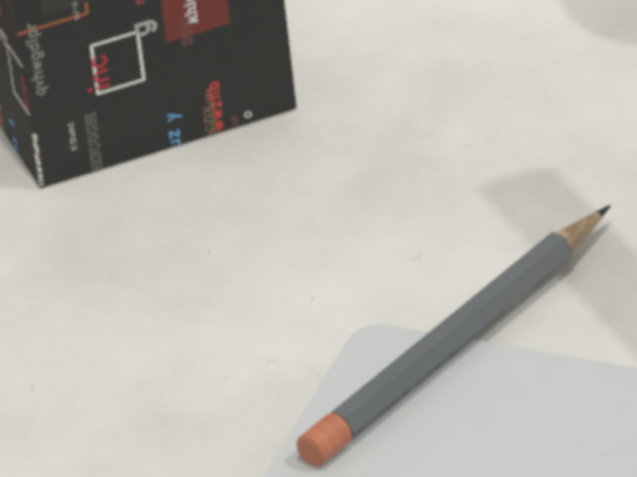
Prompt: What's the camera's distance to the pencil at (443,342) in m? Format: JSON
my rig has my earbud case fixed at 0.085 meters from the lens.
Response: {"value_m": 1.9}

